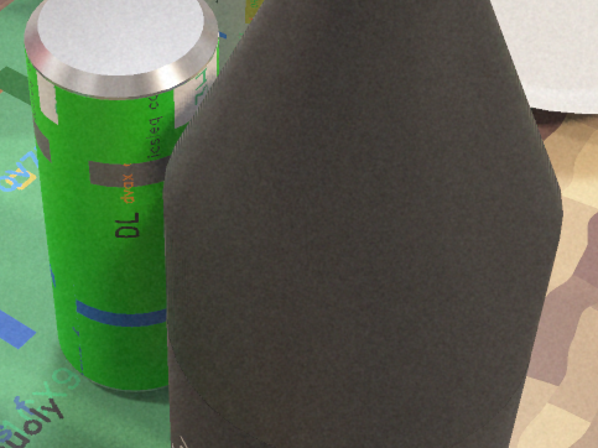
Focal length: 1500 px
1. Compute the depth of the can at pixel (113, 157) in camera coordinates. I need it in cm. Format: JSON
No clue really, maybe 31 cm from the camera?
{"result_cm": 40.3}
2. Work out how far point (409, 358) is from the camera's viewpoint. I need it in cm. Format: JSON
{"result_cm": 26.7}
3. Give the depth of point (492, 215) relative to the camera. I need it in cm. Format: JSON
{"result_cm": 26.1}
